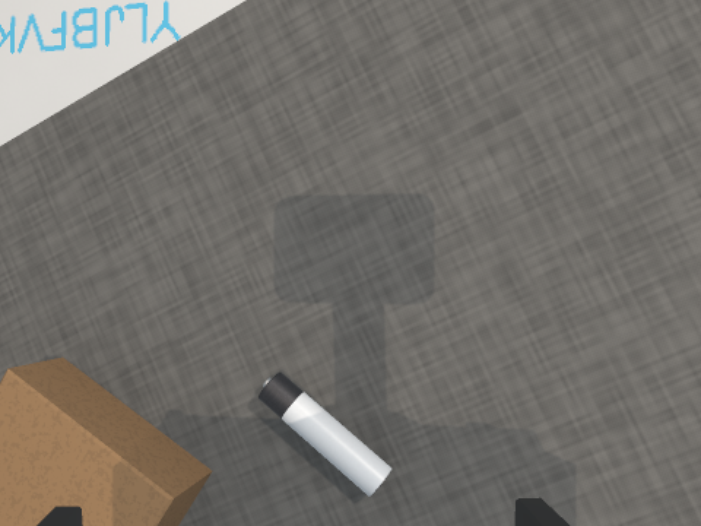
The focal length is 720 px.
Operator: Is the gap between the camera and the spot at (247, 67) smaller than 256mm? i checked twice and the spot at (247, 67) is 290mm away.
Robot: no
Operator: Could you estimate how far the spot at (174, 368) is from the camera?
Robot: 295mm
